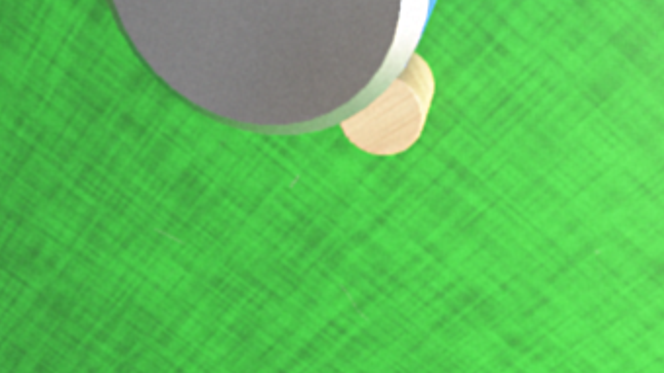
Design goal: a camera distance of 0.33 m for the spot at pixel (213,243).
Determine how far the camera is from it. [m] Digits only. 0.337
